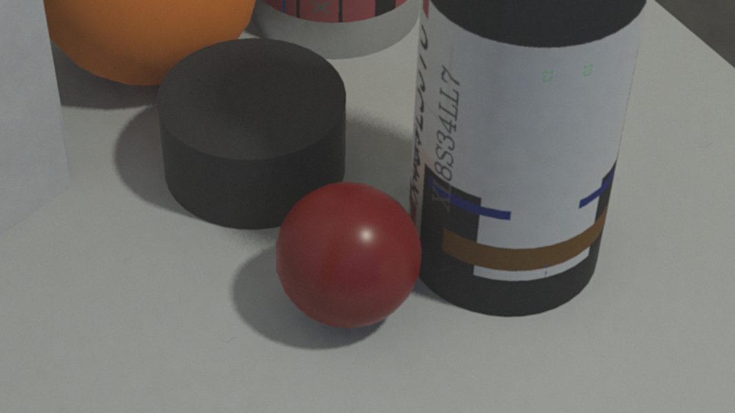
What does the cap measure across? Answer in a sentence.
It's about 54 mm across.
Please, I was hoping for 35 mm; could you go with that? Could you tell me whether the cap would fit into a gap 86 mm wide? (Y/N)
Y
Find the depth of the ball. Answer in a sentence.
The depth is 384 mm.
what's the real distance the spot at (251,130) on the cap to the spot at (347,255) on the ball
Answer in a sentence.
It's about 63 mm.
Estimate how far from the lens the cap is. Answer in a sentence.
I'd estimate 427 mm.
